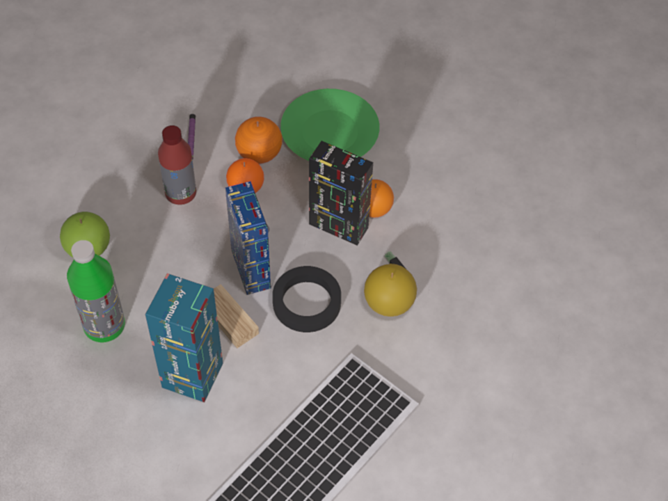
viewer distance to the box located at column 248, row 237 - 1.7 meters
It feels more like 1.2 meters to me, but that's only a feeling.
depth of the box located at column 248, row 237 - 1.7 meters
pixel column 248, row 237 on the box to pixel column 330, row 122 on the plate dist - 0.4 meters
